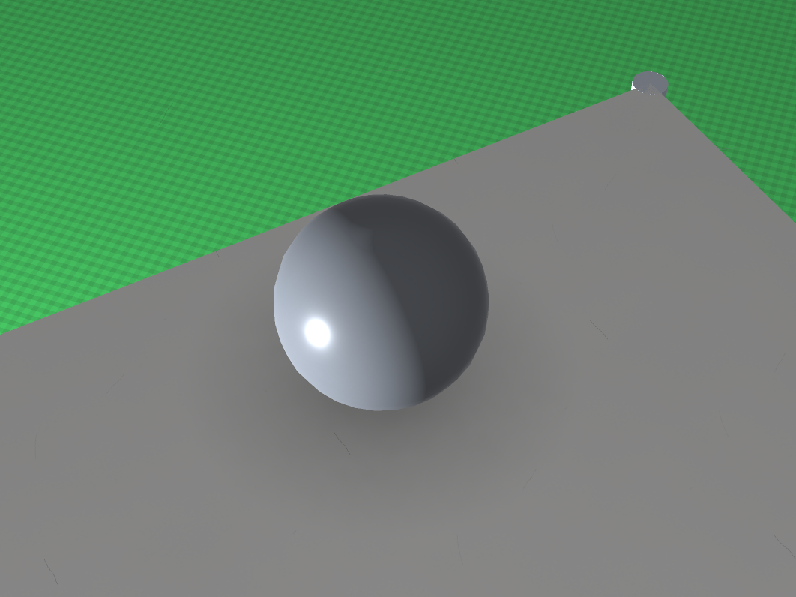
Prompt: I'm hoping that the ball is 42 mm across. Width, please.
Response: Approximately 65 mm.

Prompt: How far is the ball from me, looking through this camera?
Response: Maybe 442 mm.

